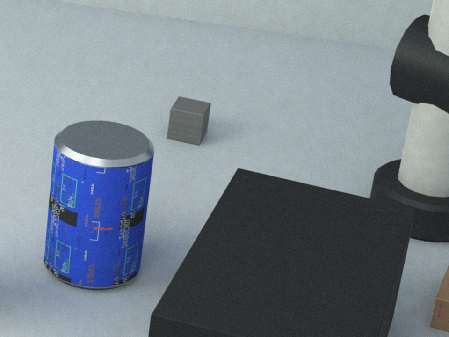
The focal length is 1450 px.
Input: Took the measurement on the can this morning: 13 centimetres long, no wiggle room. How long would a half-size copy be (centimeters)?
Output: 6.5 centimetres
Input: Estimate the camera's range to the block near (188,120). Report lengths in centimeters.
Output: 136.5 centimetres
